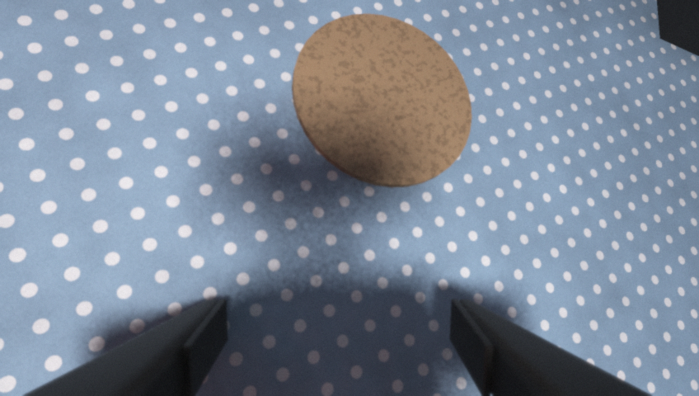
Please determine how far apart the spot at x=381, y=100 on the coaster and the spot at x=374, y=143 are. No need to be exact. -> roughly 0.02 meters
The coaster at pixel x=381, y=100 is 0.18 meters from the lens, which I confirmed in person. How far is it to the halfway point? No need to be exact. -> 0.09 meters
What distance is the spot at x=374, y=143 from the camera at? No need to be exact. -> roughly 0.17 meters
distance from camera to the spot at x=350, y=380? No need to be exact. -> roughly 0.15 meters
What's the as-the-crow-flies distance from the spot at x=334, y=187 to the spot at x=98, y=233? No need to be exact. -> roughly 0.09 meters
